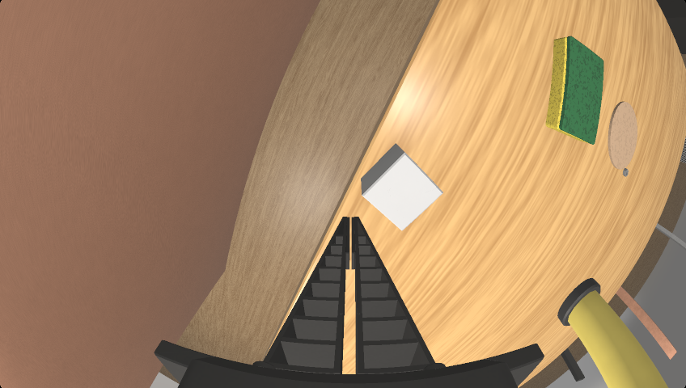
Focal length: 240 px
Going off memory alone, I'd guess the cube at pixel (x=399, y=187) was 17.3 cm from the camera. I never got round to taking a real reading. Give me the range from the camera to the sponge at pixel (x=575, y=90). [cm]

12.7 cm

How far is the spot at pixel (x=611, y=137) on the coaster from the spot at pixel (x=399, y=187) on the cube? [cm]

28.2 cm

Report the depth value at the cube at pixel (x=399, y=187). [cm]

15.4 cm

